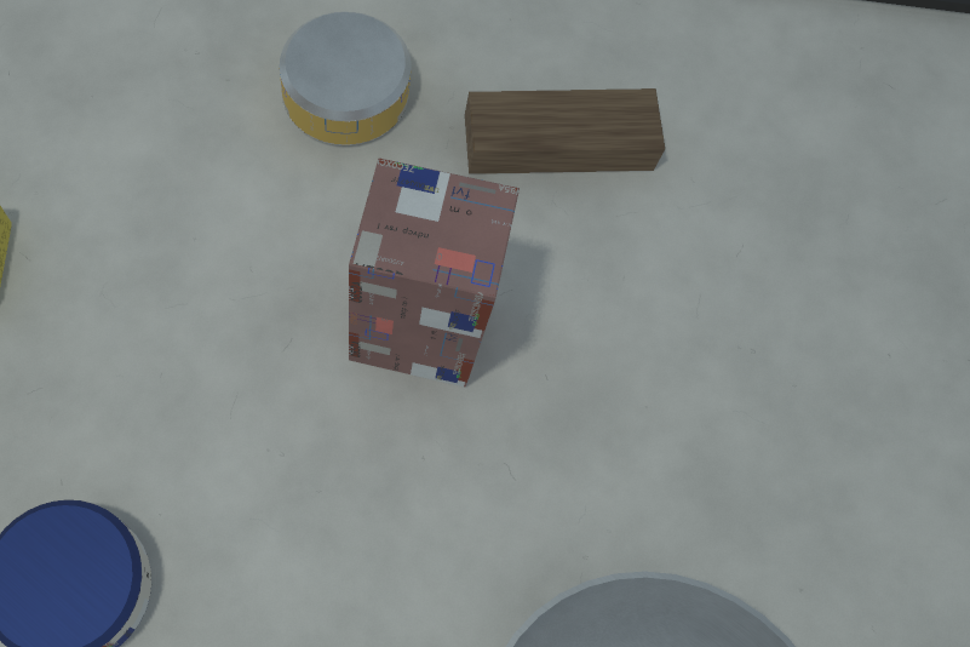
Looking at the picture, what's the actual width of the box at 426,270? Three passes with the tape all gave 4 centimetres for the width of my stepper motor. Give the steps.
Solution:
Distance from the camera ≈ 45.6 cm
Edge pixels: (351, 255), (497, 288)
Span in pixels = √((497 - 351)² + (288 - 255)²) = 150 px
Focal length ≈ 950 px
Physical span = distance from the camera · span in pixels / focal length = 45.6 · 150 / 950 = 7.2 cm
